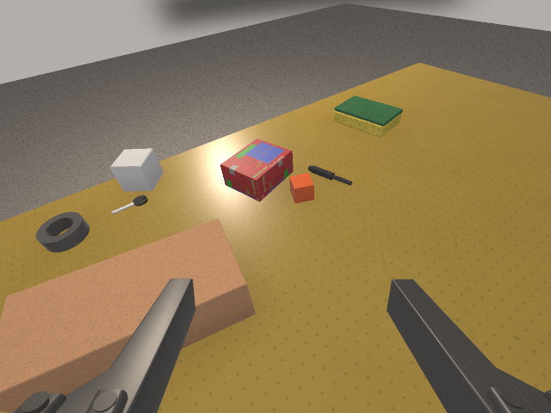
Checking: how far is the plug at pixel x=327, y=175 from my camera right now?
~40.4 centimetres
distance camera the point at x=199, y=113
~239.5 centimetres
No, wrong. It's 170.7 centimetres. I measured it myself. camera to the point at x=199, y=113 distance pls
170.7 centimetres
